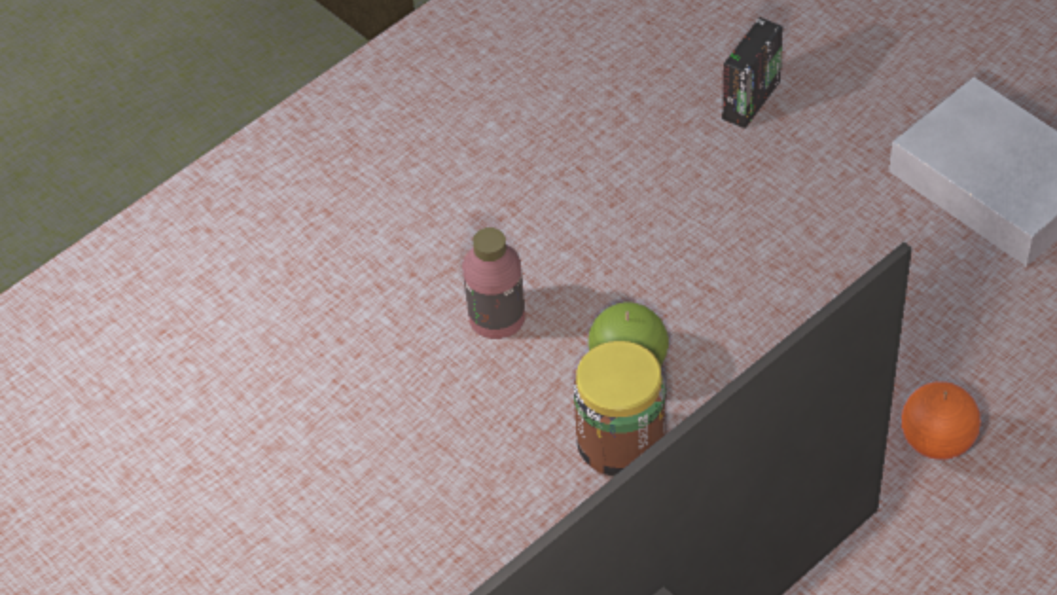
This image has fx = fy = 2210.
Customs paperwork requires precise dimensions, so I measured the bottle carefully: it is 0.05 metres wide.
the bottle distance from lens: 1.93 metres.
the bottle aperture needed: 0.05 metres.
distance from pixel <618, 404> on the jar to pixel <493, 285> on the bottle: 0.19 metres.
